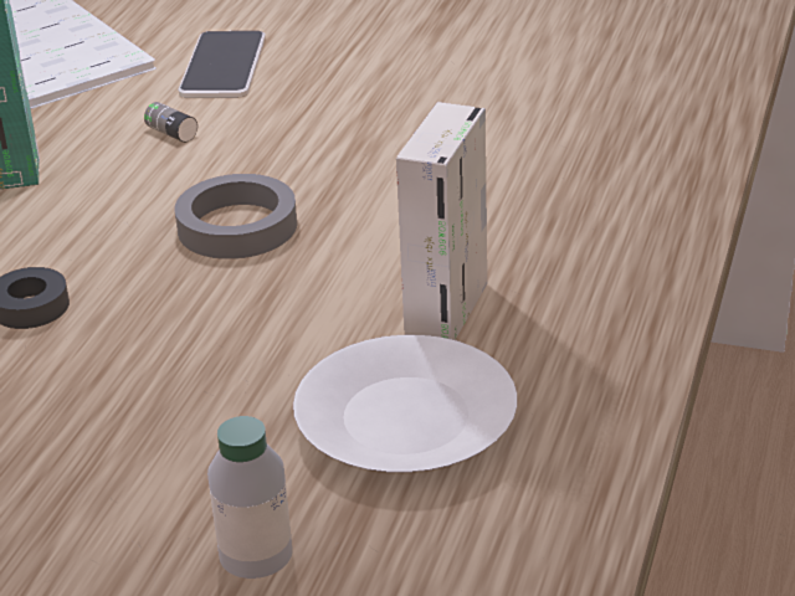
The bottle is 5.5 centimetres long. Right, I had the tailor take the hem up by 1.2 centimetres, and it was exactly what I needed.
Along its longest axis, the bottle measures 5.5 centimetres.
